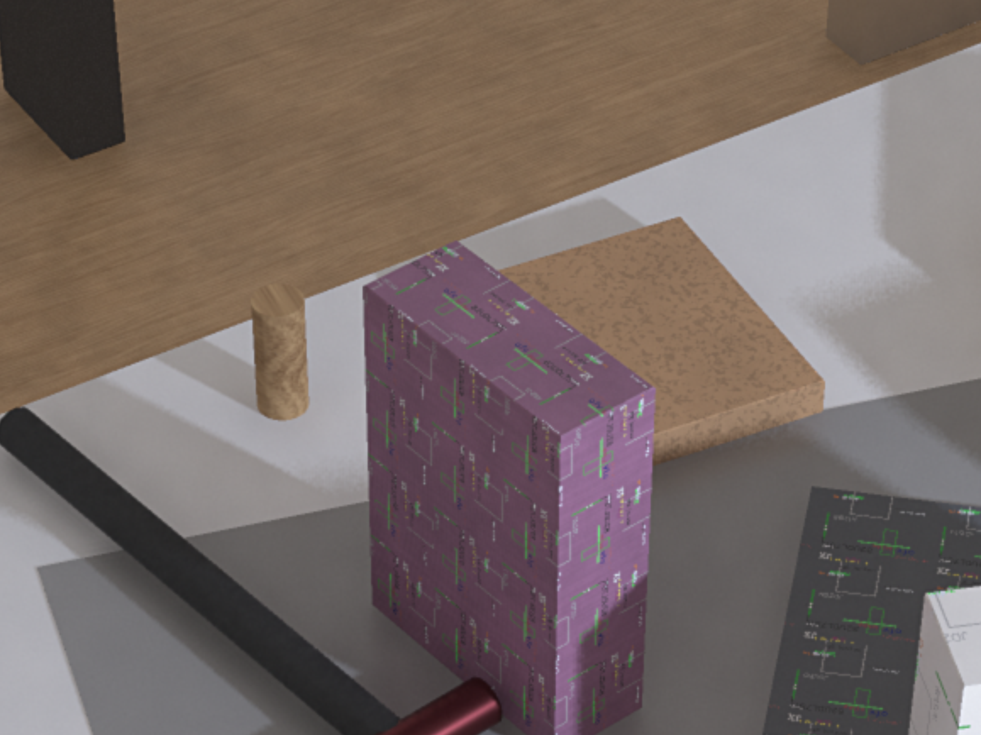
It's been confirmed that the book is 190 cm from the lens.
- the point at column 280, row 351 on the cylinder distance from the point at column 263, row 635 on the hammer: 20 cm.
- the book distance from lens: 190 cm.
